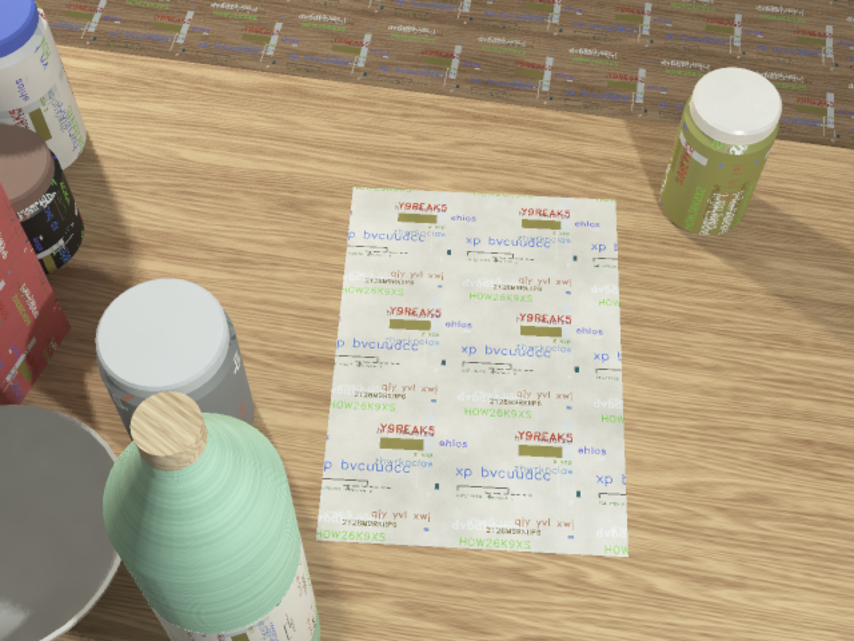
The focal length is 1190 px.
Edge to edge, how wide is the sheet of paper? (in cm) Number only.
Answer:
20.9
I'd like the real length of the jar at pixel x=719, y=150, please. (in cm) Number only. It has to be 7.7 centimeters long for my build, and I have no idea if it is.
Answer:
13.1
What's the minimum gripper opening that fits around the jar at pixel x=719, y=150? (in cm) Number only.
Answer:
6.5
